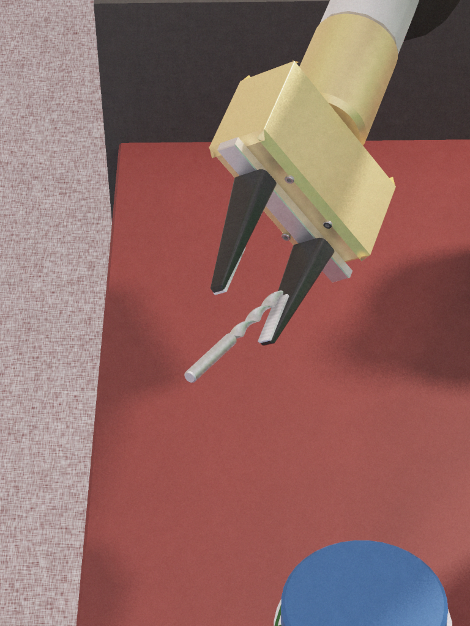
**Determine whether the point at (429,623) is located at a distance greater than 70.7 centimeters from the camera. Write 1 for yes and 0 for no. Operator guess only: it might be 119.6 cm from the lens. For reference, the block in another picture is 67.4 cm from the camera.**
1

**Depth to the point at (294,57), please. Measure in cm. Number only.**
127.7

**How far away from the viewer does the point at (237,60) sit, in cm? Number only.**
128

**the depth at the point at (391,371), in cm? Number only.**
115

